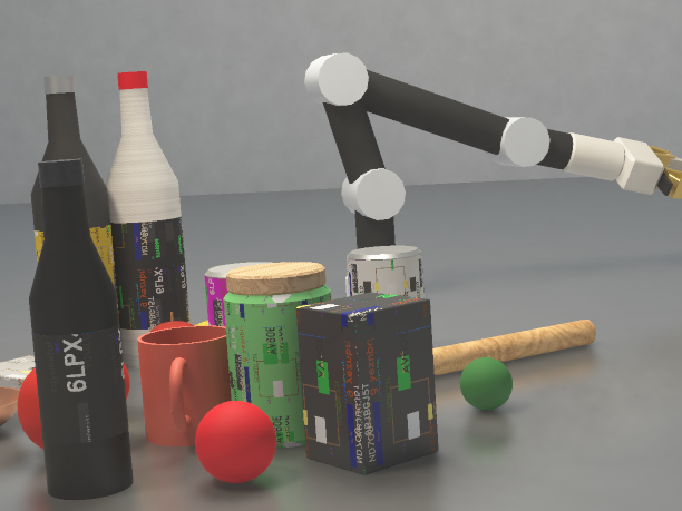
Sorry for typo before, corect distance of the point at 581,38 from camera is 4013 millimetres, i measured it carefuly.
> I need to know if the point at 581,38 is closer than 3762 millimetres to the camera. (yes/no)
no
